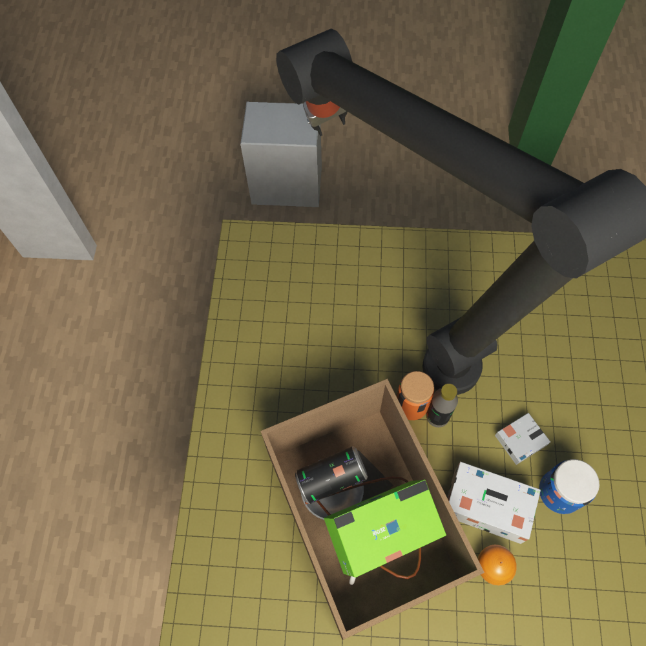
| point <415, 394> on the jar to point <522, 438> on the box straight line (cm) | 25 |
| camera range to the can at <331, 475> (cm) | 122.2 |
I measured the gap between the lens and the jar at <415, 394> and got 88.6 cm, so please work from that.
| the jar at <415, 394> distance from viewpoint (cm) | 88.6 |
